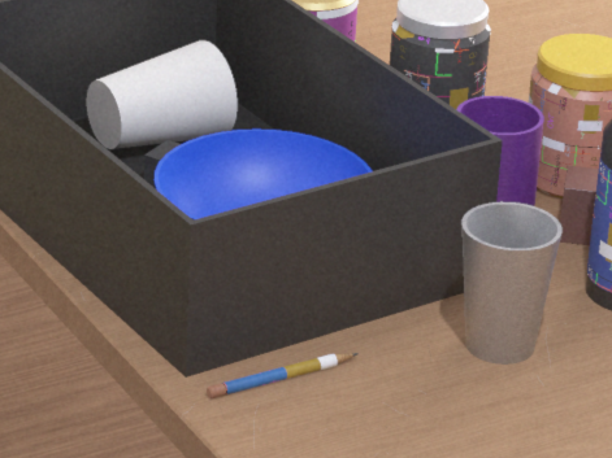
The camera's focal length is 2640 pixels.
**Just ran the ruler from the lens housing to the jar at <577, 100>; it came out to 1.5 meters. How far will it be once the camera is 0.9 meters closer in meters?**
Going by the figure you gave, it's 0.6 meters.

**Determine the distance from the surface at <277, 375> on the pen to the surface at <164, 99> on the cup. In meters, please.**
It comes to 0.25 meters.

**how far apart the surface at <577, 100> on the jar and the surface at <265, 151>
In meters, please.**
0.18 meters

